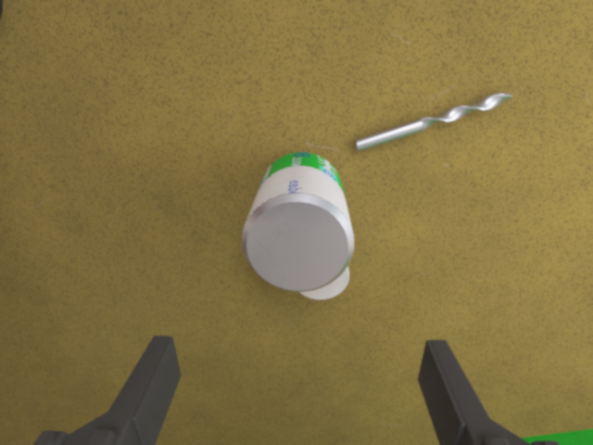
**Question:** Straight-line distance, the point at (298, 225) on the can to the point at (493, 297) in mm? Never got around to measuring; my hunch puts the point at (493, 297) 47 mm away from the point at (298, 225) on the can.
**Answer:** 266 mm.

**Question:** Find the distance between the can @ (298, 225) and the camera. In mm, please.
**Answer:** 218 mm.

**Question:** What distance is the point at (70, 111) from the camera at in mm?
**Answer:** 302 mm.

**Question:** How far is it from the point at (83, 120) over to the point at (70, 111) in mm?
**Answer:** 12 mm.

